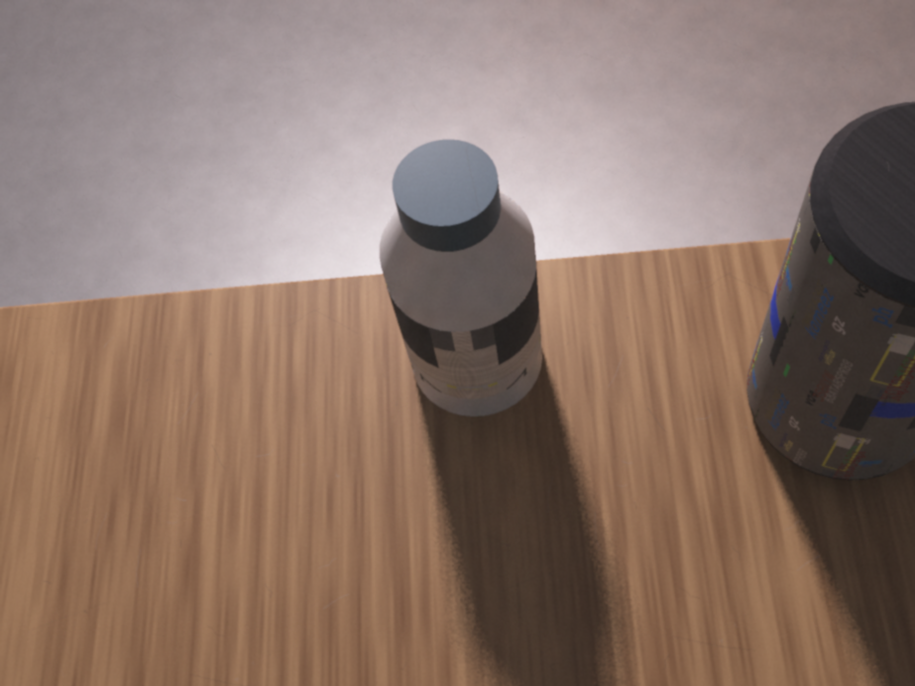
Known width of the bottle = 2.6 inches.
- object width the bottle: 2.6 inches
